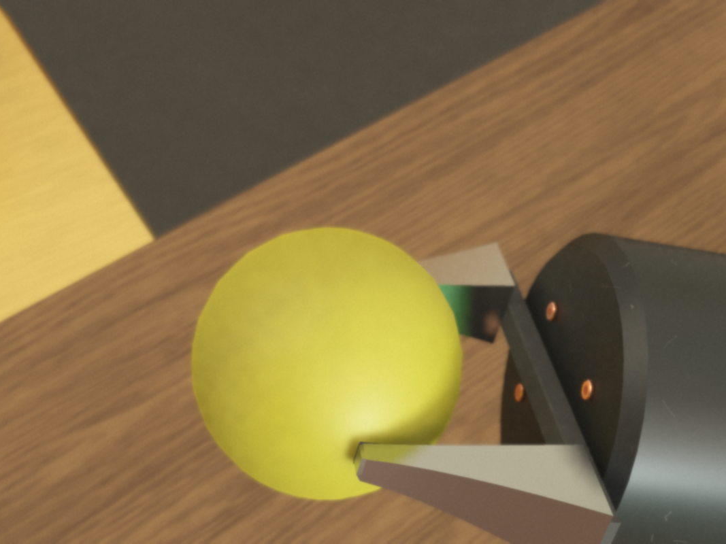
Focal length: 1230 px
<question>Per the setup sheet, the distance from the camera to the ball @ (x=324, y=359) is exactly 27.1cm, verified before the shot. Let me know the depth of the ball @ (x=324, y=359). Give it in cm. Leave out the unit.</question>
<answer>27.1</answer>
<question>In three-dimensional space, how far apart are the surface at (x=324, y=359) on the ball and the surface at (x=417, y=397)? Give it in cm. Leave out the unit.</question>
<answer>2.4</answer>
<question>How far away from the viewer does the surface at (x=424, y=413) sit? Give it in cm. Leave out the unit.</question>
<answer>28.2</answer>
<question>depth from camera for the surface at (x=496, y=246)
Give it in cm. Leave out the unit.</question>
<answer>35.8</answer>
